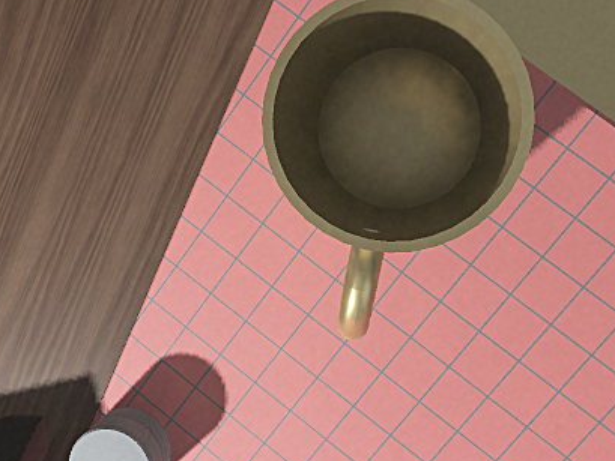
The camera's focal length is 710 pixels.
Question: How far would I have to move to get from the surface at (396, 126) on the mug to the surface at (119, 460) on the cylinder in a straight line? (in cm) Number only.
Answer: 17.9

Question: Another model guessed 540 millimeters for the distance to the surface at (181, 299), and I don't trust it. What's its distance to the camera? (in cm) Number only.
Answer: 31.1

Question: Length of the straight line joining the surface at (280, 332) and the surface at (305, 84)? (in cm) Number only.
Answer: 11.8

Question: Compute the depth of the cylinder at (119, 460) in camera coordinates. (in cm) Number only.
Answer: 29.6

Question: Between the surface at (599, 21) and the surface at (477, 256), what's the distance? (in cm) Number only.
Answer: 94.6

